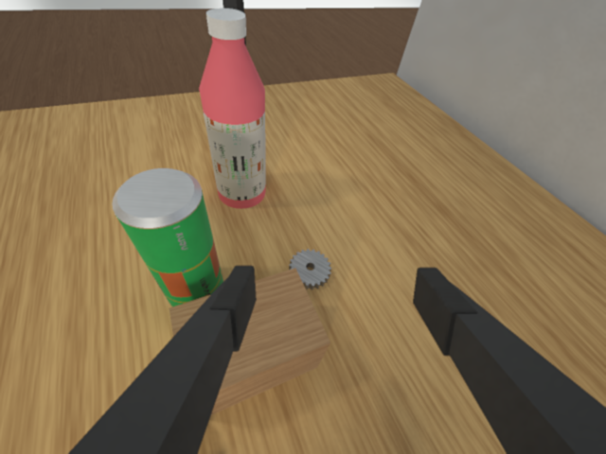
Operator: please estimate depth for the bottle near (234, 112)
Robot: 259 millimetres
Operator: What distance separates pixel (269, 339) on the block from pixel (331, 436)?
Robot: 98 millimetres
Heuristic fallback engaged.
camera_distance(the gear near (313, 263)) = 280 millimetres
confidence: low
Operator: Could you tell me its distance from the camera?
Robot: 306 millimetres
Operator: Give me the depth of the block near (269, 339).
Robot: 196 millimetres
